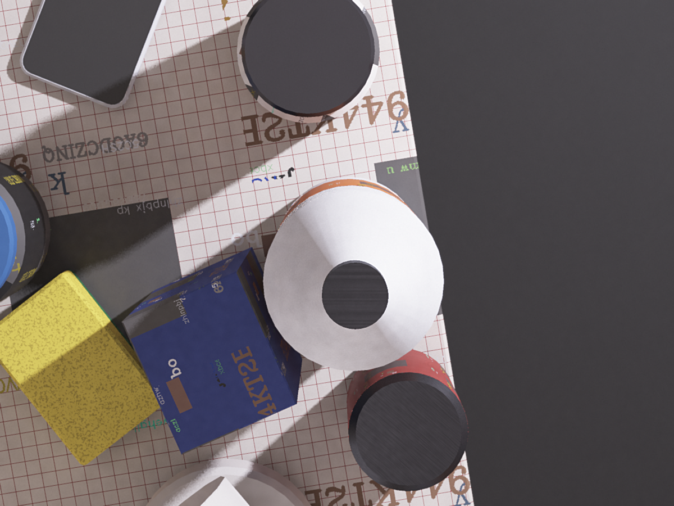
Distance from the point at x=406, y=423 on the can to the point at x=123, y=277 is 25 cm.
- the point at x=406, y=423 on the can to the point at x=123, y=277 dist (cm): 25
